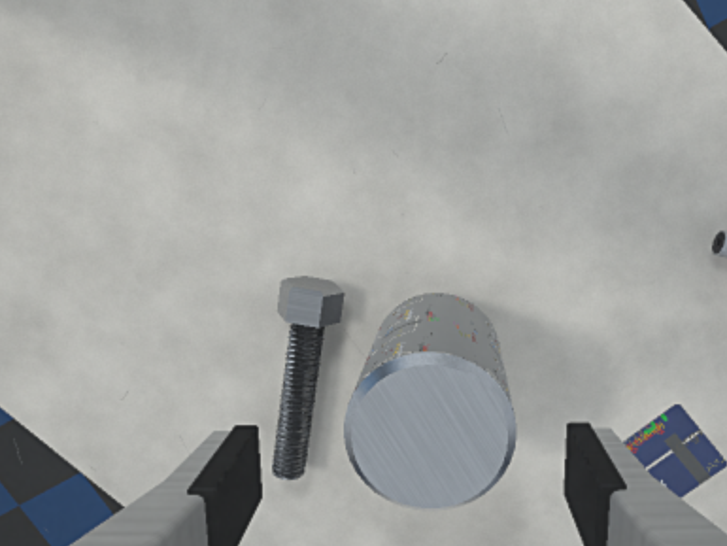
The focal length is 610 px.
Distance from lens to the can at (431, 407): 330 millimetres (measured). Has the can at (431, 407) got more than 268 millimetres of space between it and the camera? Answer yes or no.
yes

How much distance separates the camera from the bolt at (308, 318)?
440 millimetres

